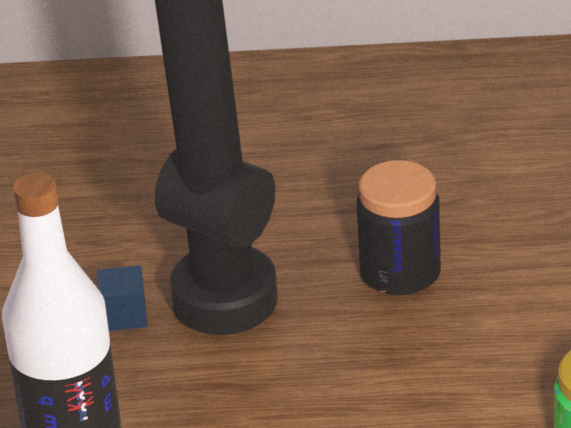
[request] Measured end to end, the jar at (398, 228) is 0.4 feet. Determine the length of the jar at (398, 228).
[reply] The overall length of the jar at (398, 228) works out to 0.4 feet.
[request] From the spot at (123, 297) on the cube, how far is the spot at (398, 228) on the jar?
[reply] The spot at (123, 297) on the cube and the spot at (398, 228) on the jar are 0.8 feet apart.
